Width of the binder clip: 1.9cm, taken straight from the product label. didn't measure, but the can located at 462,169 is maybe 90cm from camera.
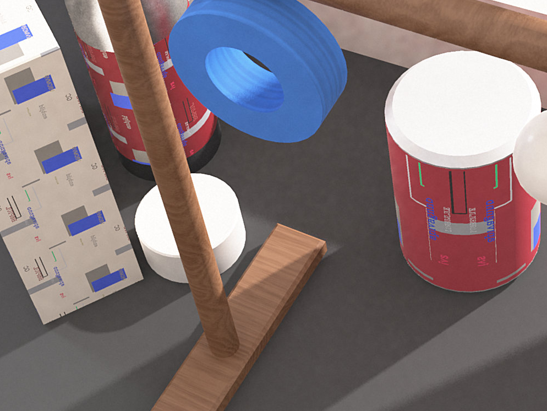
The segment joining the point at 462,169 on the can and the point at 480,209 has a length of 3cm.
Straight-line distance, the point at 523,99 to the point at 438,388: 15cm.
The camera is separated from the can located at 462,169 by 68cm.
